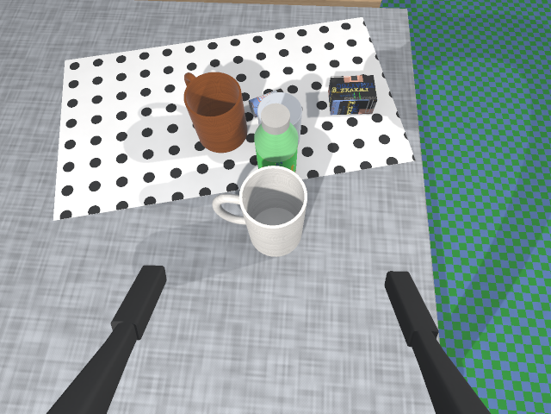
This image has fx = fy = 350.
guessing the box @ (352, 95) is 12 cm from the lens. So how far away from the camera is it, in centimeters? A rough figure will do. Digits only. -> 48
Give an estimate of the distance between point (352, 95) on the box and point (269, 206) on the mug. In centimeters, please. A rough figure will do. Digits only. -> 20
